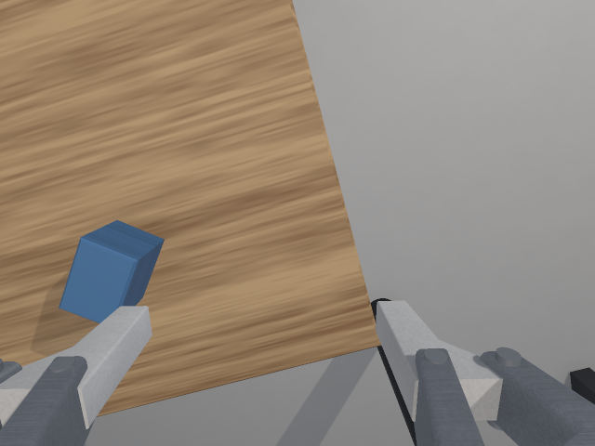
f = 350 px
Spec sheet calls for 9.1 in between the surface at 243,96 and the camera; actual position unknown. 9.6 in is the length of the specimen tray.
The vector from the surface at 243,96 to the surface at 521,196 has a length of 36.1 in.
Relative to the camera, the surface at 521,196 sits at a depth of 35 in.
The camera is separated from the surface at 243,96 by 7.5 in.
